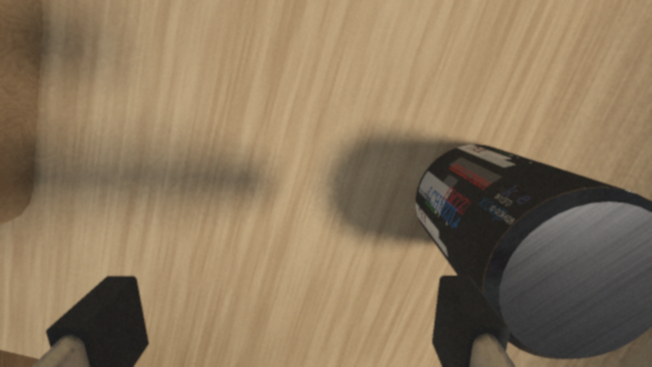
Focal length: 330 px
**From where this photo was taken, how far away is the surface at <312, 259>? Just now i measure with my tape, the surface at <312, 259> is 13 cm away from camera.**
13 cm.

